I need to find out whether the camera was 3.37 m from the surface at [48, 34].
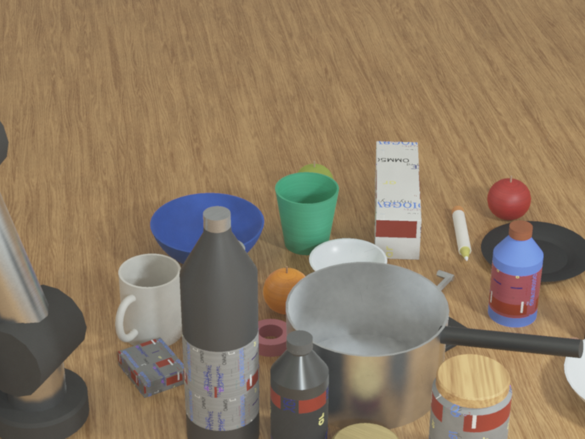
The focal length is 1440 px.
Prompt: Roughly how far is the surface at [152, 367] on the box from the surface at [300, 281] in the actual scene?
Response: 0.22 m

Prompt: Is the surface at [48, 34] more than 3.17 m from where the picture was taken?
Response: no

